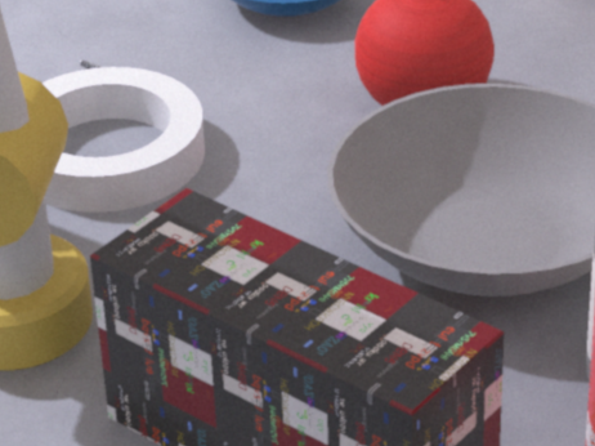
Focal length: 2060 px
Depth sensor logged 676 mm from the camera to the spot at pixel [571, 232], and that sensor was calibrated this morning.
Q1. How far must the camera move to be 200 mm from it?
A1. 476 mm.

